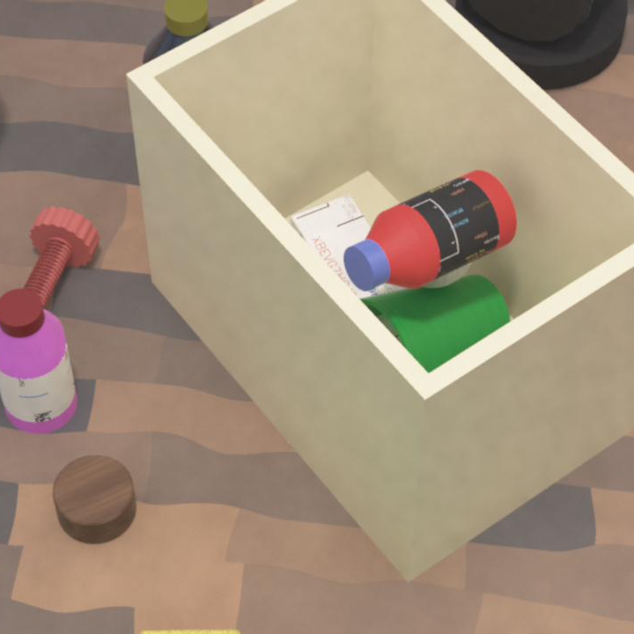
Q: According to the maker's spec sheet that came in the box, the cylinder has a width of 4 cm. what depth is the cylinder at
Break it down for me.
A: Actual size = 4.0 cm, as given
Opposite edges: (55, 507), (134, 491)
Apparent size = sqrt((134 - 55)^2 + (507 - 491)^2) = 81 px
Focal length: about 1810 px
Depth = focal length * actual size / apparent size = 1810 * 4.0 / 81 = 89.4 cm
